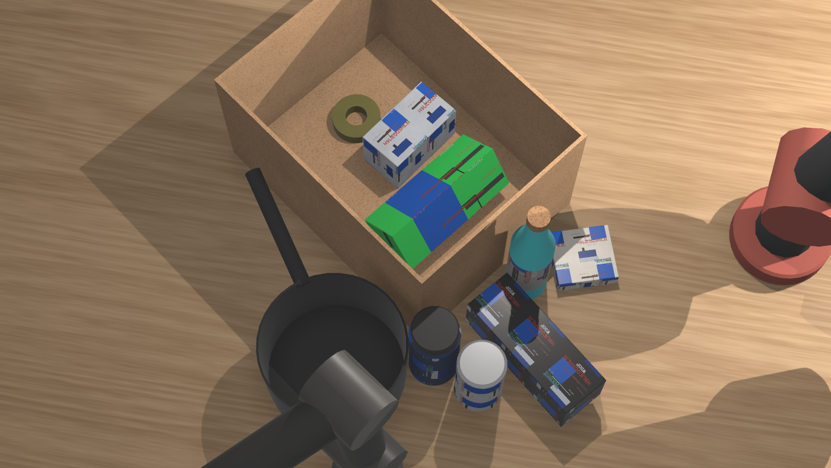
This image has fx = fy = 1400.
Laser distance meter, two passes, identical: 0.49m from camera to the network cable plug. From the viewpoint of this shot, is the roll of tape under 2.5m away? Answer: yes
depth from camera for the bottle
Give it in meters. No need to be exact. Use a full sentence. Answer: Along the camera's viewing axis, the bottle is 1.8m out.
